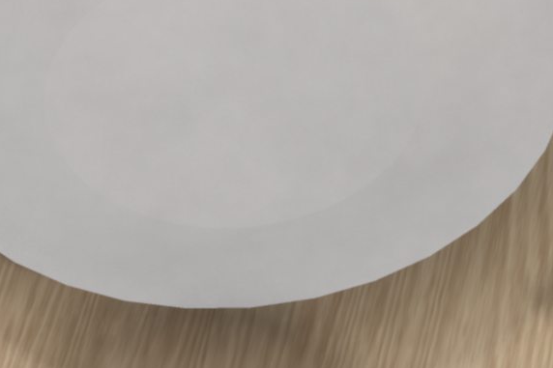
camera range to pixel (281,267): 829 millimetres
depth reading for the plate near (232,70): 899 millimetres
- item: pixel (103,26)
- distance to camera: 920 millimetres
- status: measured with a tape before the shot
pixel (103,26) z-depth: 920 millimetres
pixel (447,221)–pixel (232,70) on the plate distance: 102 millimetres
